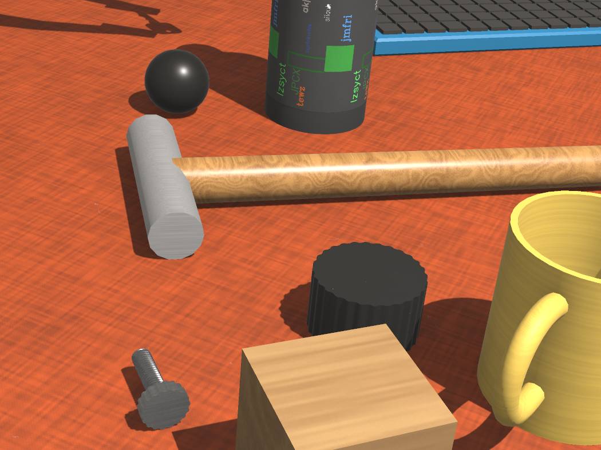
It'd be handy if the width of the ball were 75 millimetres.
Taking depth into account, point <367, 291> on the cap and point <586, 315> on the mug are 99 millimetres apart.
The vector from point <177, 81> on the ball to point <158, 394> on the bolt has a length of 277 millimetres.
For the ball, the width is 39 millimetres.
